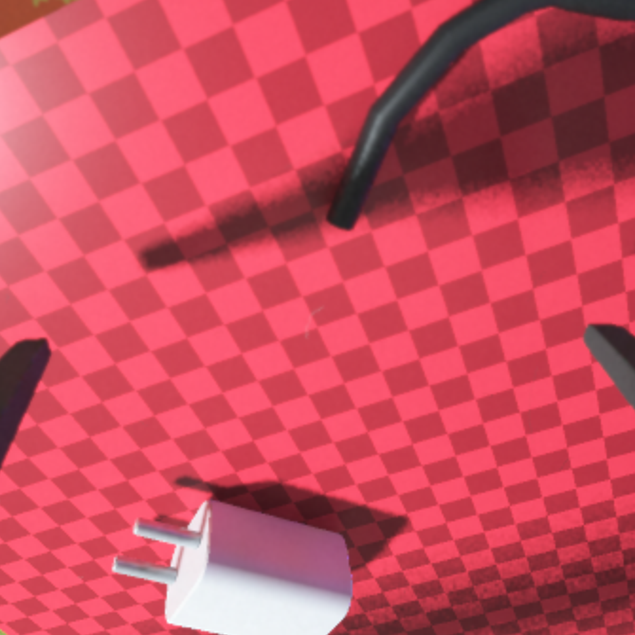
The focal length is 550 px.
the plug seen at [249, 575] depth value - 15.3 centimetres.
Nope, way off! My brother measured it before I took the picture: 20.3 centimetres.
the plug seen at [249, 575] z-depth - 20.3 centimetres.
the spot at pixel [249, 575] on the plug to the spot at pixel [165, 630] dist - 10.8 centimetres.
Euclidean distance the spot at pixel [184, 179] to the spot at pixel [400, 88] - 5.9 centimetres.
